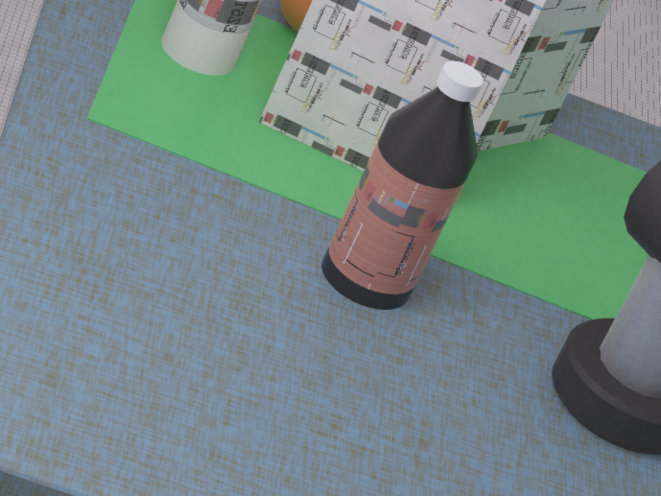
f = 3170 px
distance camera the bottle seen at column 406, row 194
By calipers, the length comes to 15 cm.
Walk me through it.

True size ~ 15.0 cm (your figure)
Endpoints: (355, 301), (467, 65)
Size in pixels = sqrt((467 - 355)**2 + (301 - 65)**2) = 261 px
Distance from the camera = focal length * true size / size in pixels = 3170 * 15.0 / 261 = 182.2 cm
